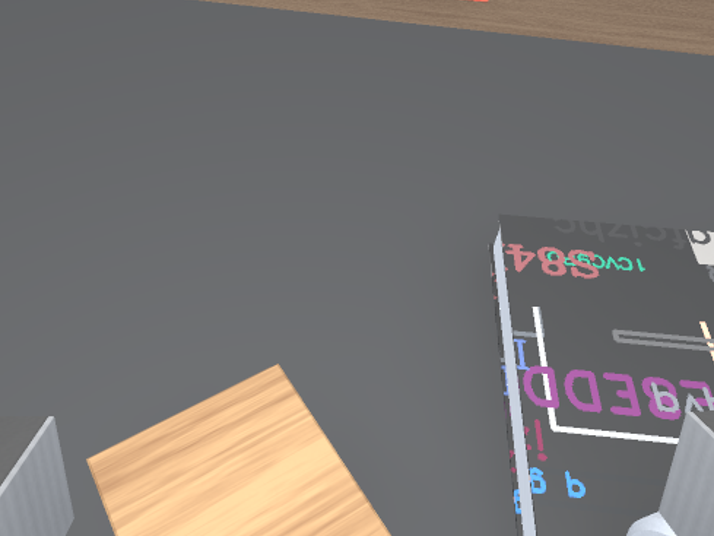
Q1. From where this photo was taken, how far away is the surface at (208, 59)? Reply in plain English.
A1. 32.1 cm or so.

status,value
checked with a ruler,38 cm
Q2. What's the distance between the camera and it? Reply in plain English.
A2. According to the information above, 38 cm.

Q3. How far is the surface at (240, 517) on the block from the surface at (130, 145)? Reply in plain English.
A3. 23.9 cm

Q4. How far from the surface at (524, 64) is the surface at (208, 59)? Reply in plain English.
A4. It comes to 20.3 cm.

